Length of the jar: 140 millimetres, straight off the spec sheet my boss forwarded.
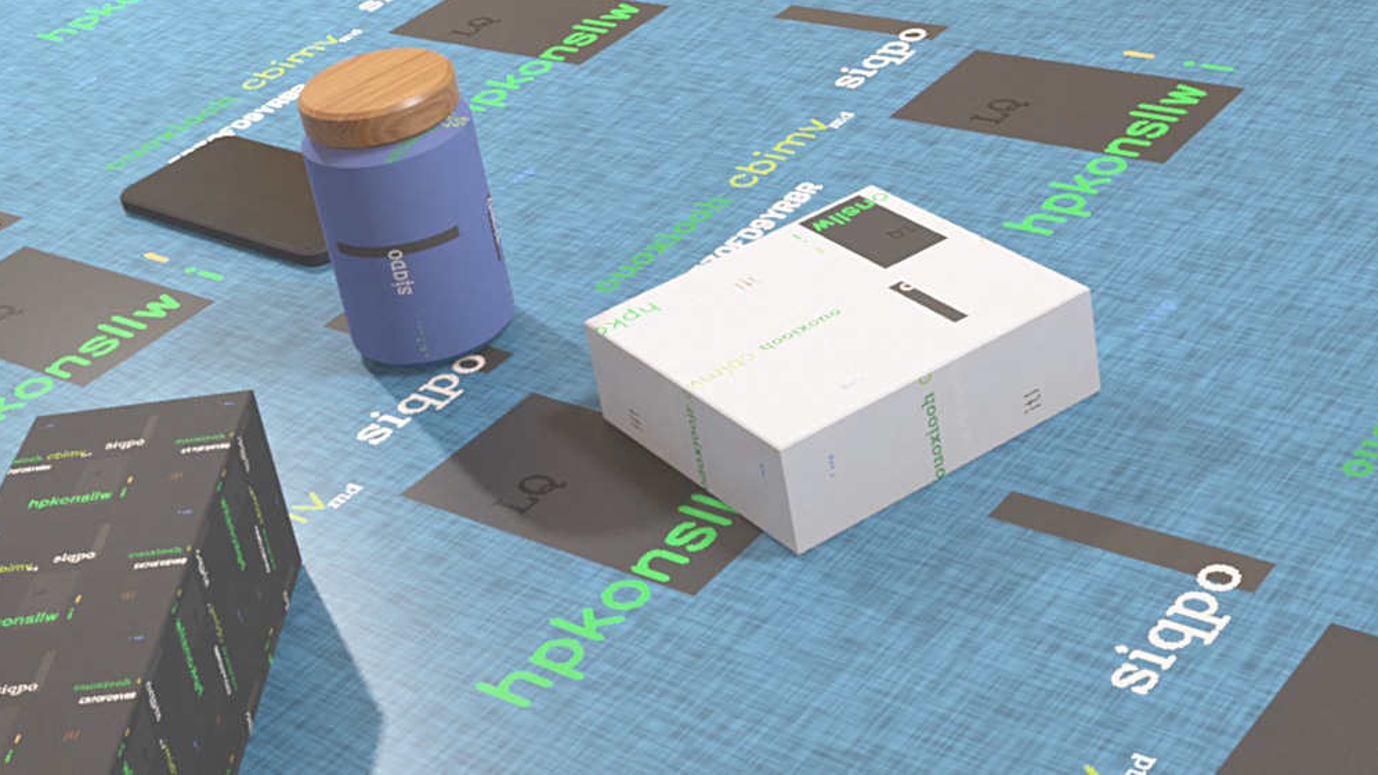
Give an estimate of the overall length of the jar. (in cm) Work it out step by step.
True span ≈ 14.0 cm, as given
No estimate is needed, so the answer is 14.0 cm.
